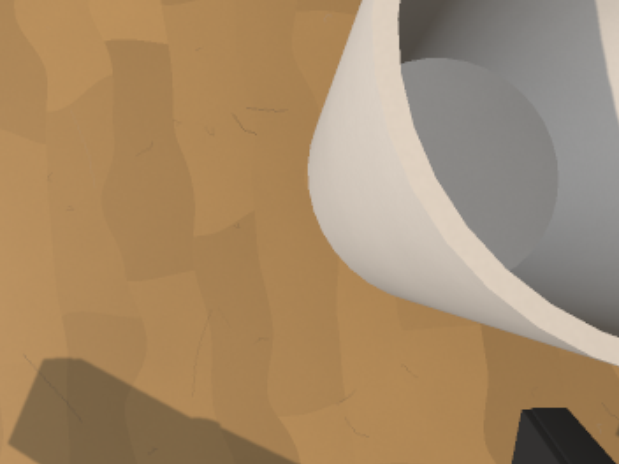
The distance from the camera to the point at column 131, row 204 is 0.18 metres.
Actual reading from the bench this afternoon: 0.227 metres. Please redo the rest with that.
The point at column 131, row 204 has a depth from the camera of 0.227 metres.
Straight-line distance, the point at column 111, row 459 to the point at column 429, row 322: 0.09 metres.
